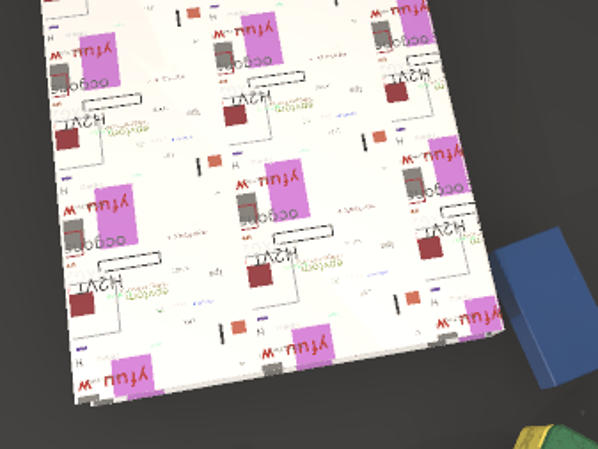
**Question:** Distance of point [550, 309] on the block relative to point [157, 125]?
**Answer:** My estimate is 14.2 cm.

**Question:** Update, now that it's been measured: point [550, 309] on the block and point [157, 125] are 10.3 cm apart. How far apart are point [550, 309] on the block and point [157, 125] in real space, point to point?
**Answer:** I get 10.3 cm.

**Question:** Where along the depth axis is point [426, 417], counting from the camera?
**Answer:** The depth is 18.2 cm.

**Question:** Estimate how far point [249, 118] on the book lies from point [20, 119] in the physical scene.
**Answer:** Straight line: 6.1 cm.

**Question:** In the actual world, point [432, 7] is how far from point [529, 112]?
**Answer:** Straight line: 4 cm.

